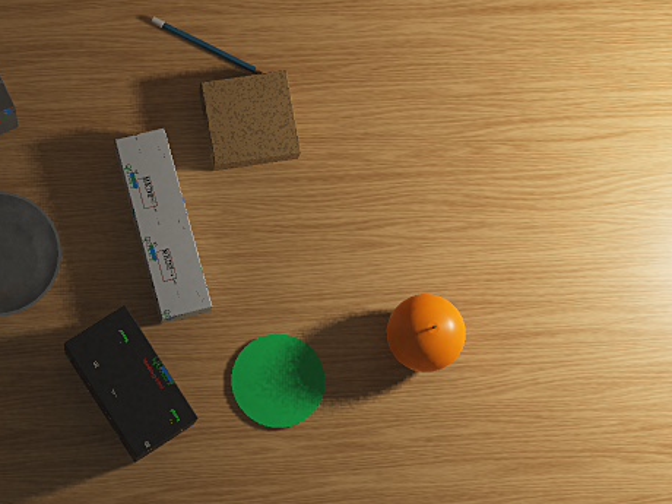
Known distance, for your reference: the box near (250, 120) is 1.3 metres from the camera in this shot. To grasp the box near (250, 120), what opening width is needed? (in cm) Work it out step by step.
Depth ≈ 130.0 cm (your figure)
Endpoints: (206, 127), (293, 113)
Size in pixels = √((293 - 206)² + (127 - 113)²) = 88 px
Focal length ≈ 1670 px
Physical size = depth · size in pixels / focal length = 130.0 · 88 / 1670 = 6.9 cm
